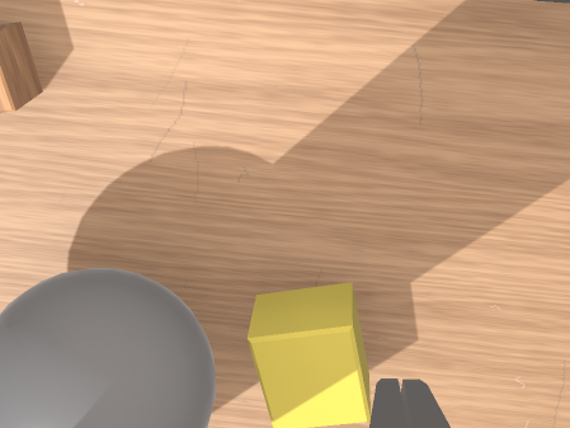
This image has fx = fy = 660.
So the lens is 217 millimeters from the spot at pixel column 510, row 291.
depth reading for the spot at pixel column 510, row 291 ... 217 millimeters
